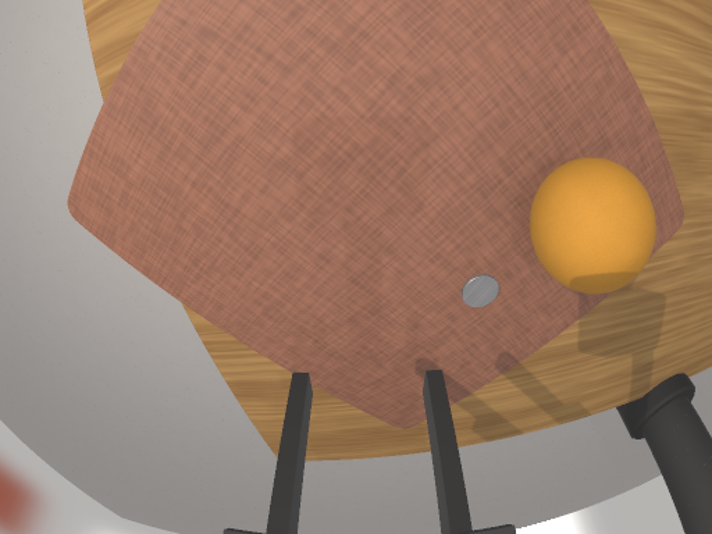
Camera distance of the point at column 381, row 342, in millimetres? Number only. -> 193
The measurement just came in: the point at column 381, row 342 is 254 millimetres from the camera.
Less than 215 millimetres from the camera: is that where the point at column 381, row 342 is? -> no
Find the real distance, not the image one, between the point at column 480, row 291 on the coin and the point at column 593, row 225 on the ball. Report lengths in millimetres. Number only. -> 104
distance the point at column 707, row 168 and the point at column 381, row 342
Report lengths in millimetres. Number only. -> 307
